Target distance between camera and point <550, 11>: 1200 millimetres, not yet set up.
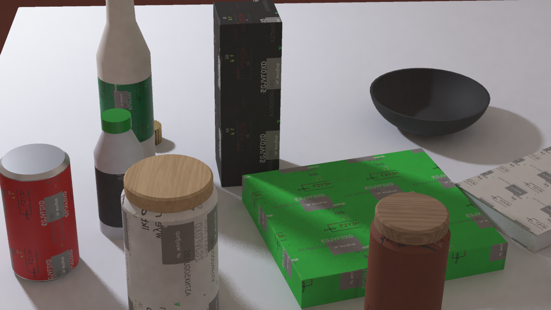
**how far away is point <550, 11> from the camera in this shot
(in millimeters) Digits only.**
1599

